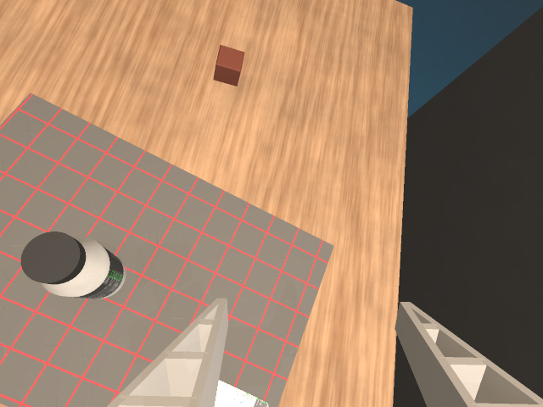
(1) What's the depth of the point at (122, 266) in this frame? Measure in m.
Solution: 0.298 m
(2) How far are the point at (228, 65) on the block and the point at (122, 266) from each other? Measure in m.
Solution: 0.254 m
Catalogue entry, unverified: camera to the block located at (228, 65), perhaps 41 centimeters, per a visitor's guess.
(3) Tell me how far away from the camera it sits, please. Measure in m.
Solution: 0.382 m
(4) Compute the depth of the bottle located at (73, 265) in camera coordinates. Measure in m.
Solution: 0.189 m
